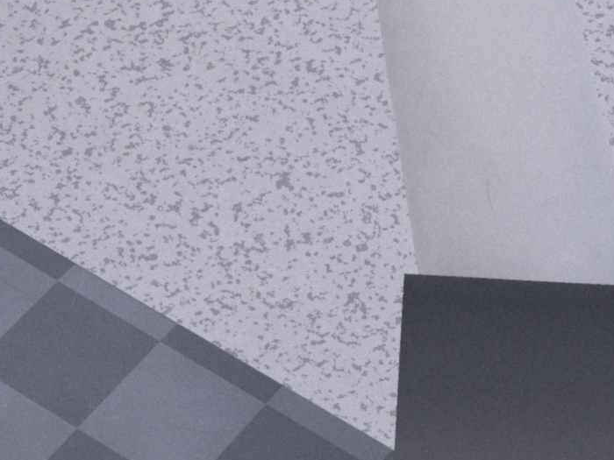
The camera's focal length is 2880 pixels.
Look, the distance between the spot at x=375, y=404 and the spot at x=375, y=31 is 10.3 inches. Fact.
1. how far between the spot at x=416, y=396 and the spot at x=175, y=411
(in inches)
12.6
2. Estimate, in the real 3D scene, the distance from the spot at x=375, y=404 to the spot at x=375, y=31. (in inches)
10.3
